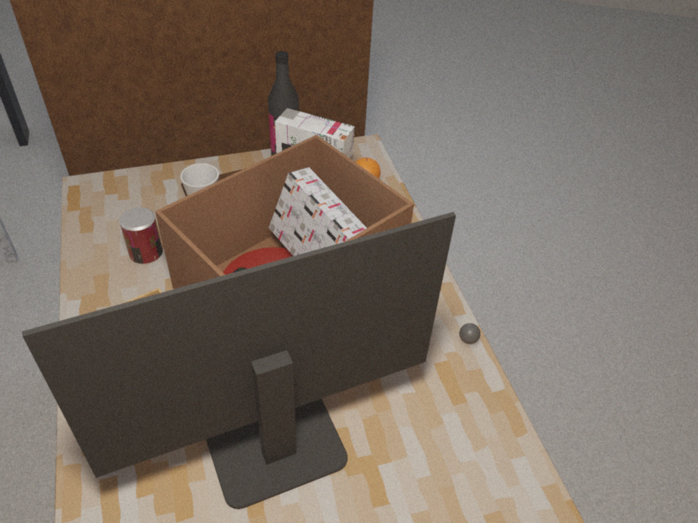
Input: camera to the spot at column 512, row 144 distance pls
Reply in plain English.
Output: Along the camera's viewing axis, the spot at column 512, row 144 is 126.4 inches out.
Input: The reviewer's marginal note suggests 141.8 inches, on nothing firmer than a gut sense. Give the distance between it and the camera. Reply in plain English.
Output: Along the camera's viewing axis, the spot at column 512, row 144 is 126.4 inches out.
